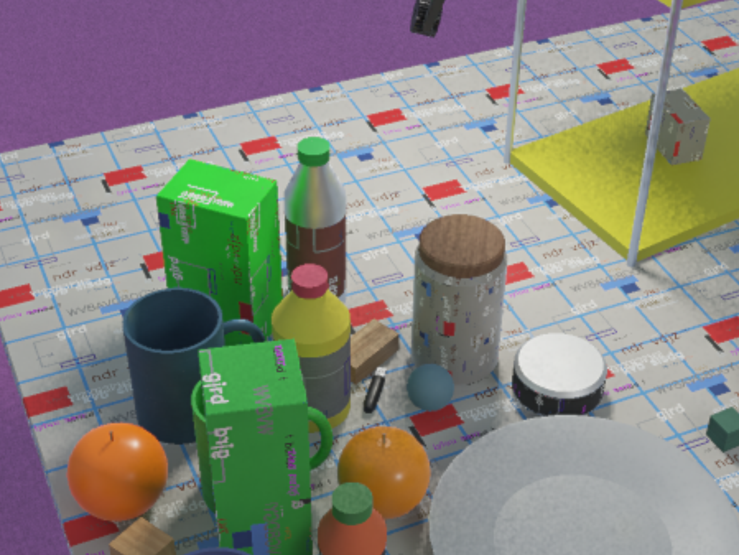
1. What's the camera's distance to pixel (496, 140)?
152.5 cm
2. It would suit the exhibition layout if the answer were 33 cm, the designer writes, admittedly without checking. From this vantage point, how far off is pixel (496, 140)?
152.5 cm
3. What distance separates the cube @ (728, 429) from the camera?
113.7 cm
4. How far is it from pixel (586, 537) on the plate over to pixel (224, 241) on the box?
40.3 cm
